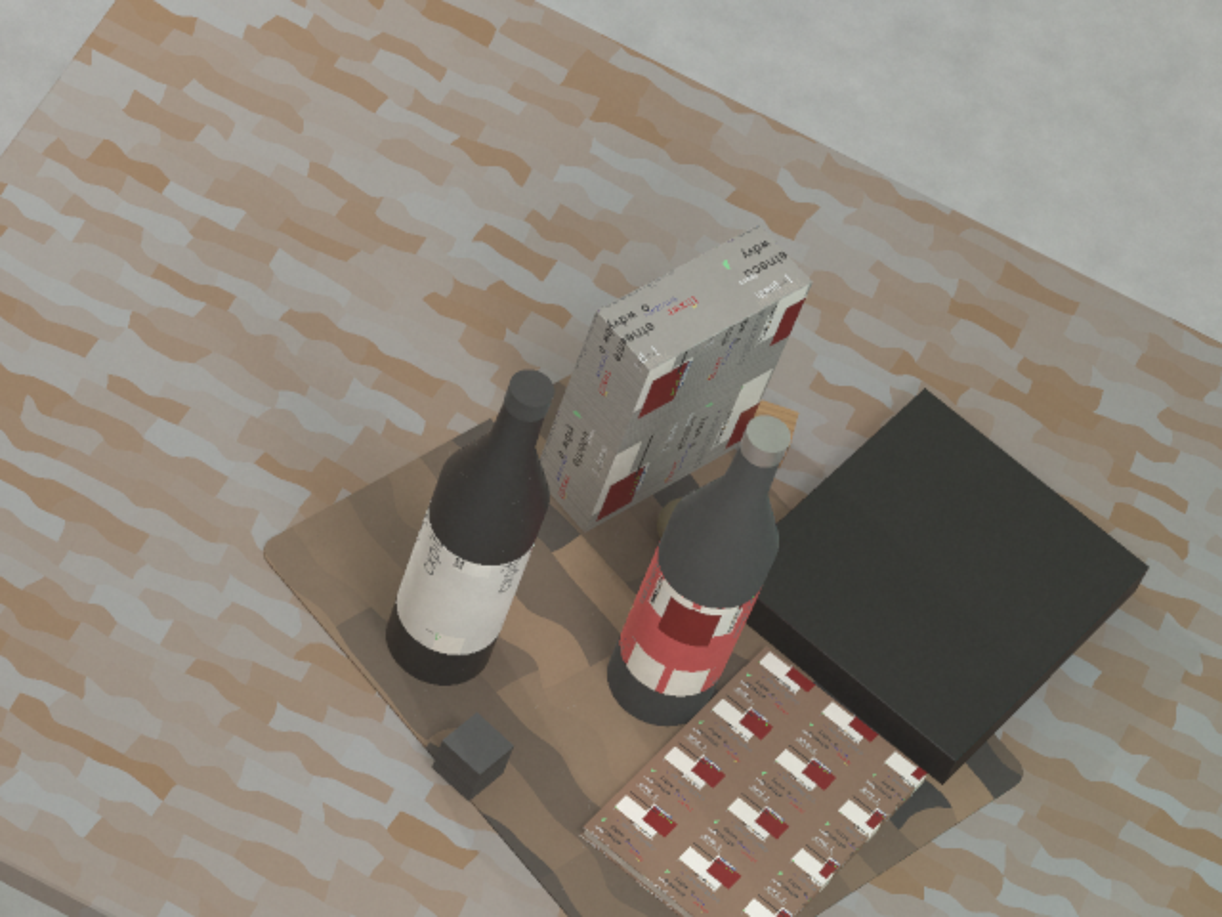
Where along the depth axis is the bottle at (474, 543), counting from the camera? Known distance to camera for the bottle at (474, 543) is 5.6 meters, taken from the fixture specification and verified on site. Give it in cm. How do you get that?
Distance from the camera ≈ 560.0 cm (from the question)
Answer: 560.0 cm
